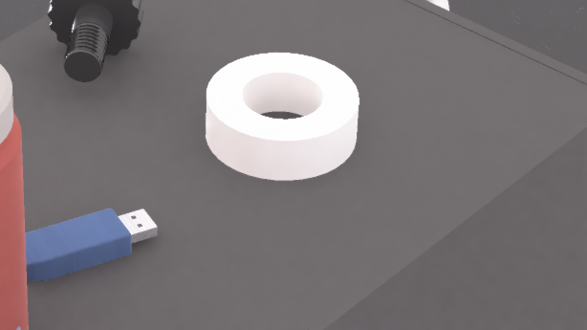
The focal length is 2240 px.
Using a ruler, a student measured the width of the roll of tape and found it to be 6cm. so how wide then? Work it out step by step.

True span = 6.0 cm (given)
There's nothing to calculate: the width is 6.0 cm.
